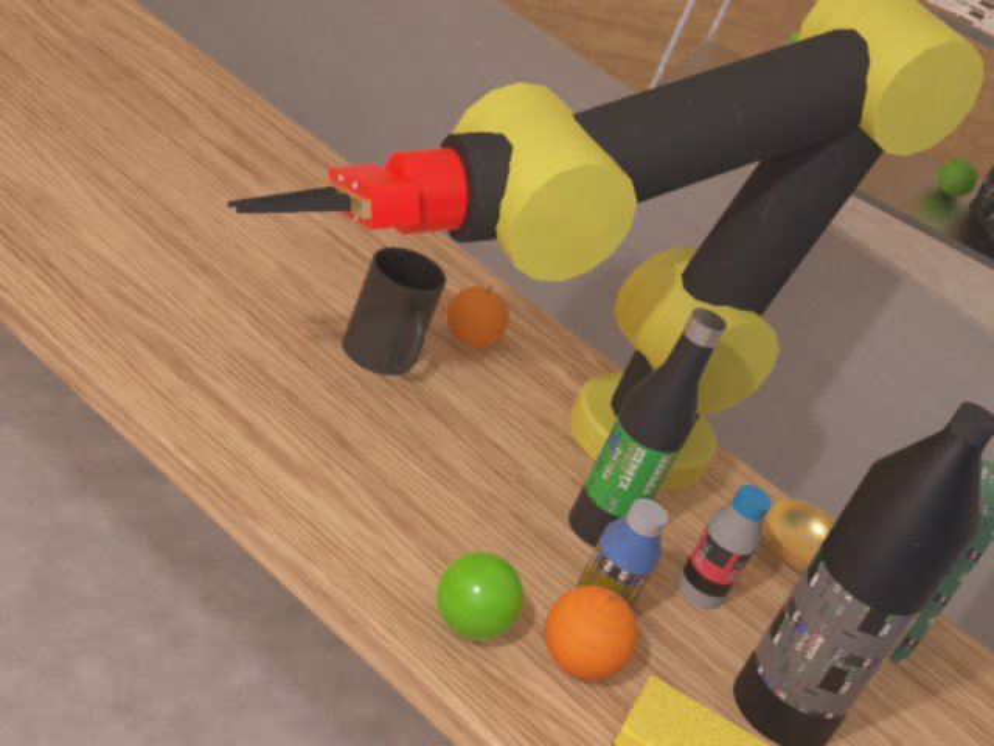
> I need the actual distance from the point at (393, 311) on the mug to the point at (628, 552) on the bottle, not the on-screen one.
~32.8cm
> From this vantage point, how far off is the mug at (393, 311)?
~135.9cm
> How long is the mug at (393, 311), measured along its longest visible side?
~11.7cm
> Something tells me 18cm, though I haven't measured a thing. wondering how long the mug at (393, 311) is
~11.7cm
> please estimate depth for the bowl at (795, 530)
~142.1cm
